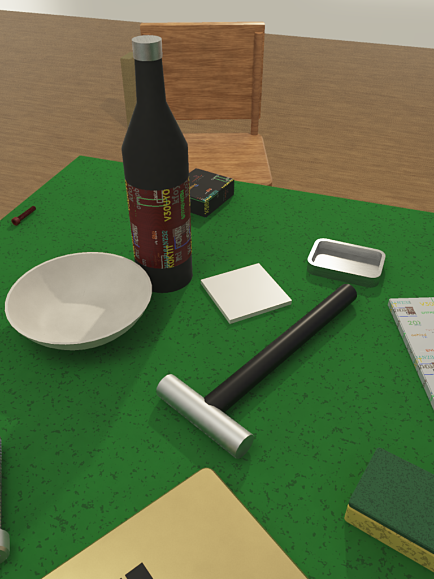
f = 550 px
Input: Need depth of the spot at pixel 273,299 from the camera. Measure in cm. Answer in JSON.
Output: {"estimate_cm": 69.3}
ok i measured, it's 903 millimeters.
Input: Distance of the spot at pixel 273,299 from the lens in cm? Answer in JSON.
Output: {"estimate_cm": 90.3}
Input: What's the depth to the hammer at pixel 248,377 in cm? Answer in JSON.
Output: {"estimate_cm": 74.1}
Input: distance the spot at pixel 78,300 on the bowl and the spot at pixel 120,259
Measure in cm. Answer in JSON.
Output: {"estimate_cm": 9.6}
